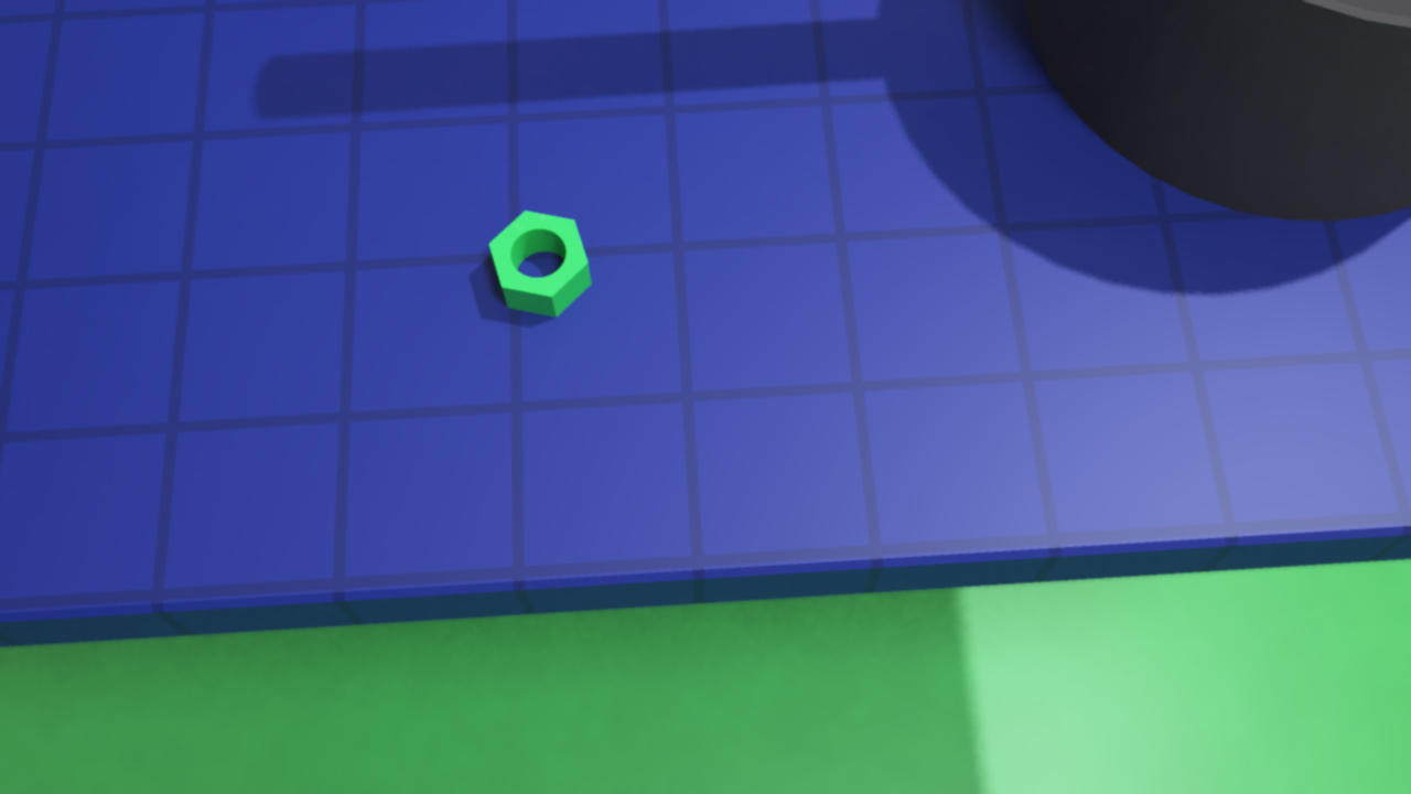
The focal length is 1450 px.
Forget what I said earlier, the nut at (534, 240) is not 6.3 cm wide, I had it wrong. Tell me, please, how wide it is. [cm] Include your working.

Depth ≈ 42.0 cm
Opposite edges: (499, 276), (583, 251)
Apparent span = √((583 − 499)² + (276 − 251)²) = 88 px
Real span = depth × apparent span ÷ focal length = 42.0 × 88 ÷ 1450 = 2.5 cm
